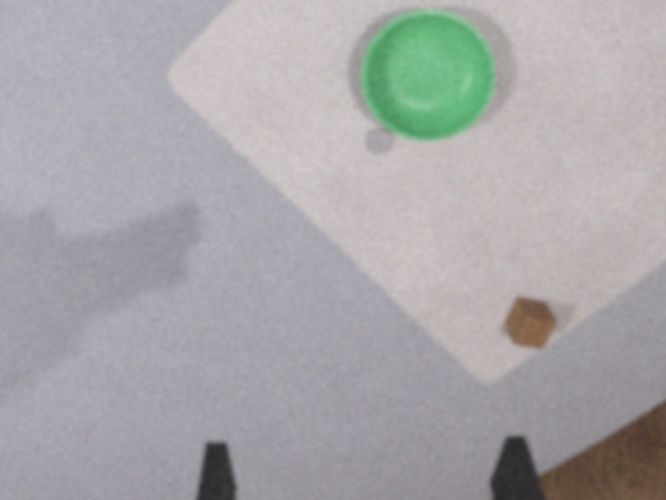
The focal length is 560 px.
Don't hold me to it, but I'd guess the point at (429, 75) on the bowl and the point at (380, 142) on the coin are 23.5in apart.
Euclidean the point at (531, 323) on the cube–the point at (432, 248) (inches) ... 3.9
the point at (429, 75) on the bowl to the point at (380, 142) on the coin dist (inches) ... 2.2
